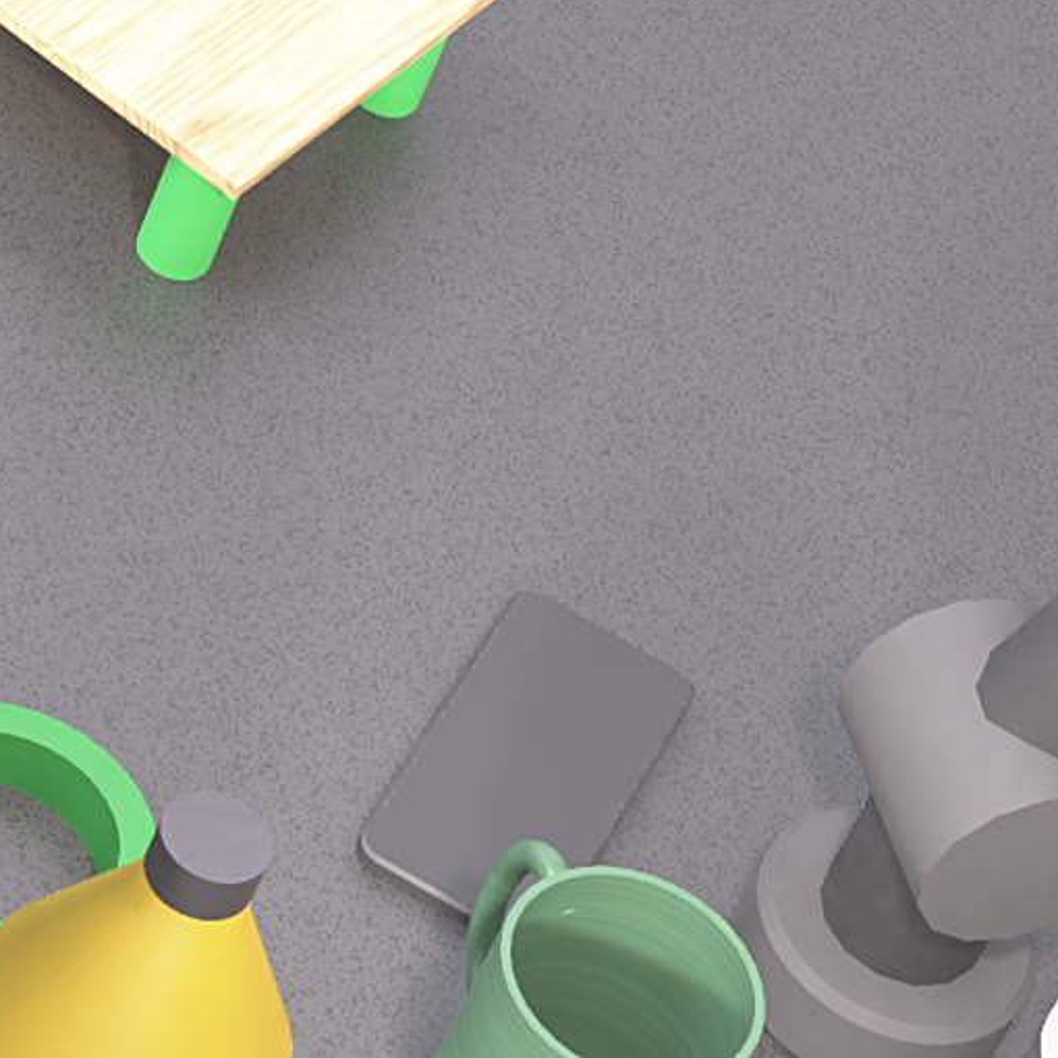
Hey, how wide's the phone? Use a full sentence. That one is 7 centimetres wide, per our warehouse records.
Edge to edge, the phone spans 7 centimetres.
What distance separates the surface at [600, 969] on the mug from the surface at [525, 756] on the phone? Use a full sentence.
The distance from the surface at [600, 969] on the mug to the surface at [525, 756] on the phone is 15 centimetres.
